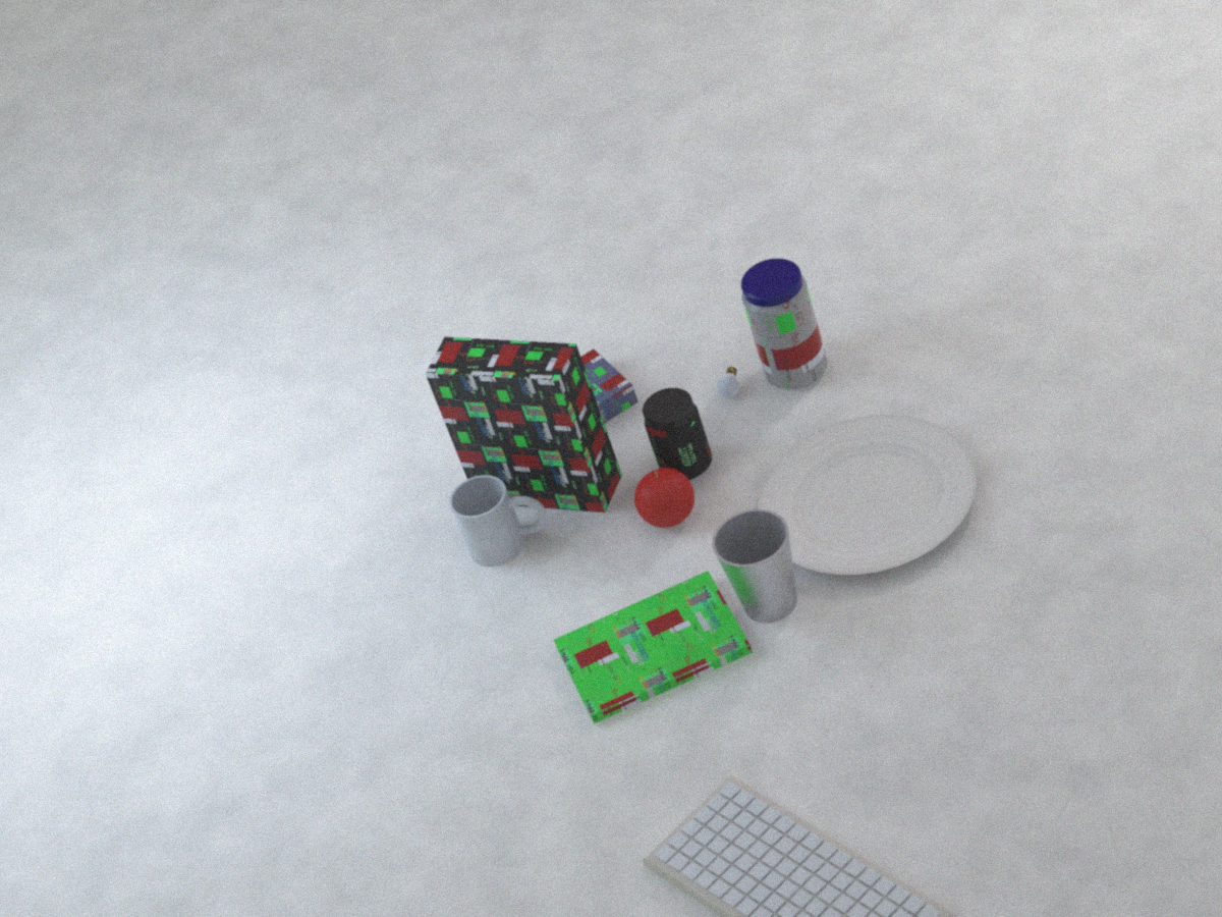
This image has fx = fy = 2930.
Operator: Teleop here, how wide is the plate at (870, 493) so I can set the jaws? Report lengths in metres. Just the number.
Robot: 0.22
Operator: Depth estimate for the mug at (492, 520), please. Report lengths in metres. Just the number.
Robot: 3.23
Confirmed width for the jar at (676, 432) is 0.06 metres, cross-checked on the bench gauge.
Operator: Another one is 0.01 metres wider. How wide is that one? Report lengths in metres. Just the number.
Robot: 0.07
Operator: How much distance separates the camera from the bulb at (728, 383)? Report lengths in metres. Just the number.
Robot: 3.31
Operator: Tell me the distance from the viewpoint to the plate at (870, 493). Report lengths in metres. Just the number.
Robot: 3.15
